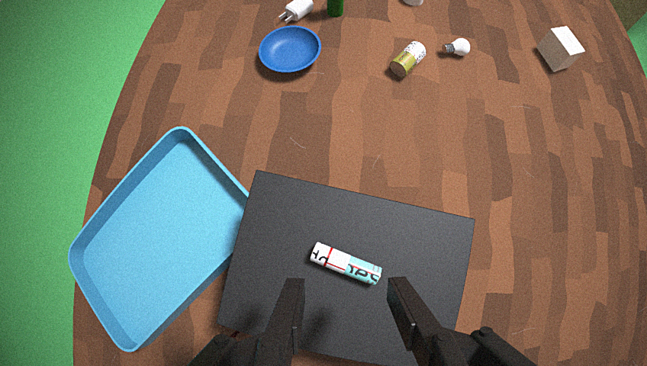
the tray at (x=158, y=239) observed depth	32 cm
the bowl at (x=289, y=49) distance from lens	38 cm
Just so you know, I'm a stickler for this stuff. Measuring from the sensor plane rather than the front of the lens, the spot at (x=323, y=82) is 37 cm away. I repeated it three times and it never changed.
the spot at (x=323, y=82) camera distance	37 cm
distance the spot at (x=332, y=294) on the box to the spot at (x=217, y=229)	17 cm
